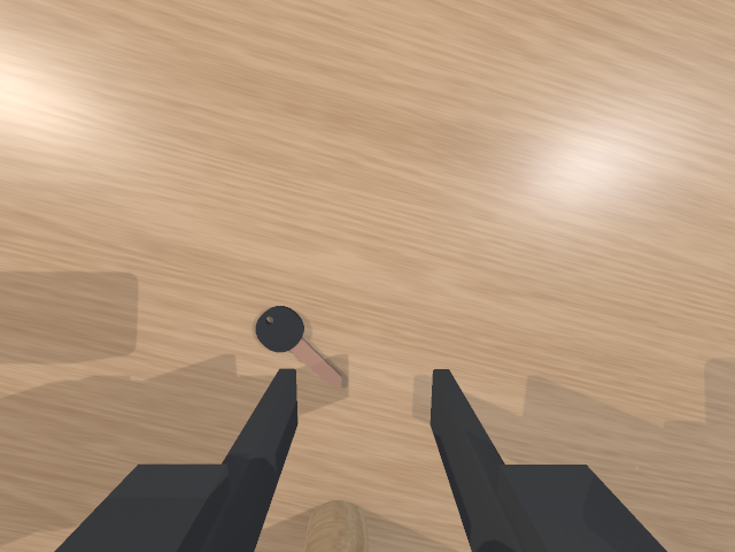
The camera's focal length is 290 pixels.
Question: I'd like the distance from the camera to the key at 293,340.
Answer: 139 mm

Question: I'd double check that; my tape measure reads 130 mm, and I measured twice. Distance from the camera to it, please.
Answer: 130 mm

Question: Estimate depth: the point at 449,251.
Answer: 128 mm

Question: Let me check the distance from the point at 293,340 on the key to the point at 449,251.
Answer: 81 mm

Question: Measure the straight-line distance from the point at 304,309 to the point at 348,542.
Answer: 105 mm

